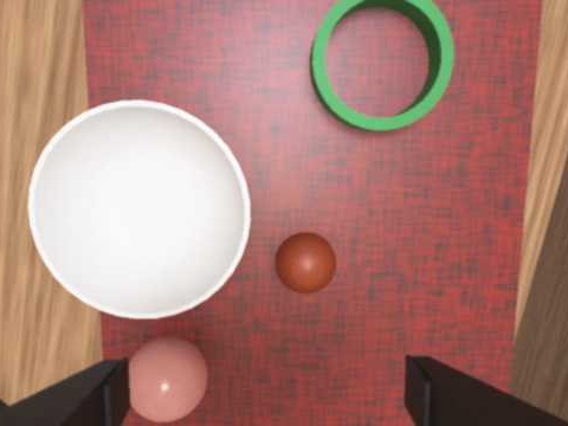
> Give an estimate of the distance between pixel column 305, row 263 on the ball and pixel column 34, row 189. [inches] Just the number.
7
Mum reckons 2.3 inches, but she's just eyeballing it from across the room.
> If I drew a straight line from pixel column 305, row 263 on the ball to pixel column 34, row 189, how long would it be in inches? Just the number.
7
